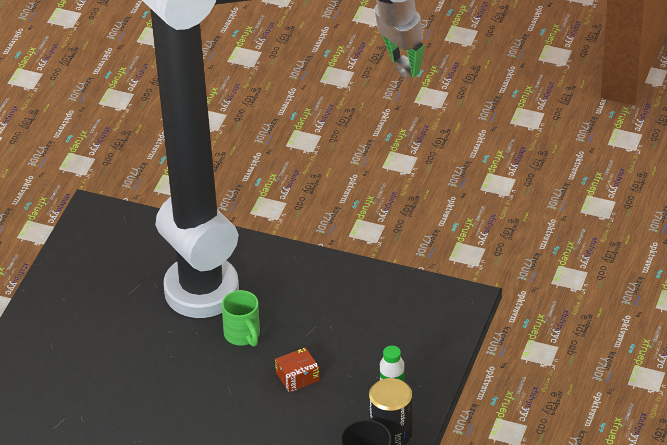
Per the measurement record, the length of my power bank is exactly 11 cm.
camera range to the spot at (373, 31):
685 cm
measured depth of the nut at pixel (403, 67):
493 cm
